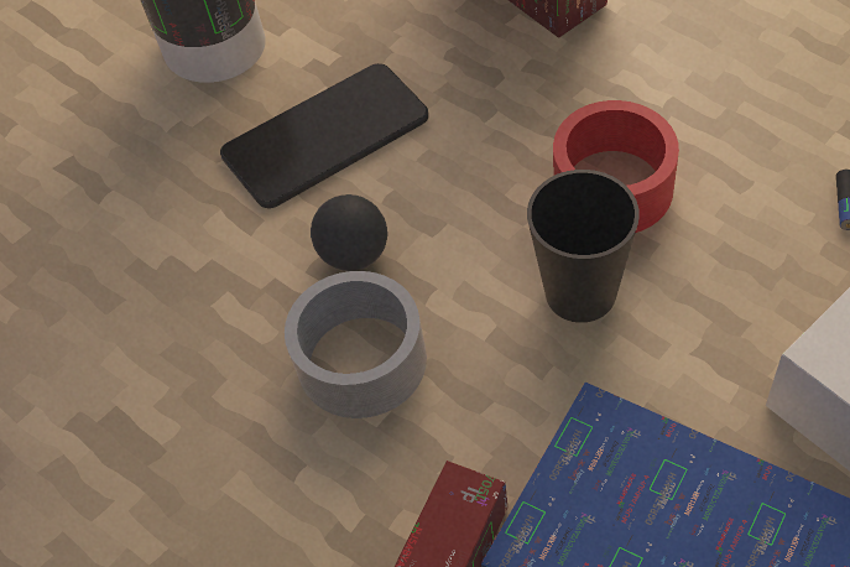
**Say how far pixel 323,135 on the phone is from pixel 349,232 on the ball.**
14.2 cm

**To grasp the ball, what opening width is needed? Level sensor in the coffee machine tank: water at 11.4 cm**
5.4 cm

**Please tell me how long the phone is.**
16 cm

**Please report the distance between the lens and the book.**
73.3 cm

